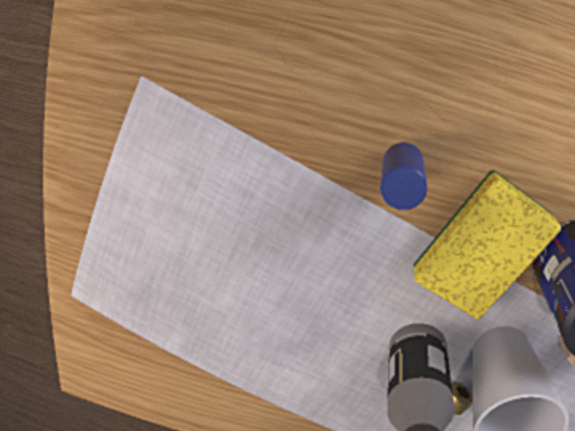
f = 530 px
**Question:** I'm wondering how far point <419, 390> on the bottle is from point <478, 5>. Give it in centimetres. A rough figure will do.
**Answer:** They're about 30 cm apart.

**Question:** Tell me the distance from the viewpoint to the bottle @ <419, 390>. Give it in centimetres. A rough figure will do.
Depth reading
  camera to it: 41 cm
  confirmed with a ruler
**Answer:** No need to estimate: it's 41 cm.

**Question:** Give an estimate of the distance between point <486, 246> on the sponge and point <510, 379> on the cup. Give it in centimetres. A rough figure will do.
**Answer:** I get 11 cm.

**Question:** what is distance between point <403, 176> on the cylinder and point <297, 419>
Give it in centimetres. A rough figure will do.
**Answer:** I get 34 cm.

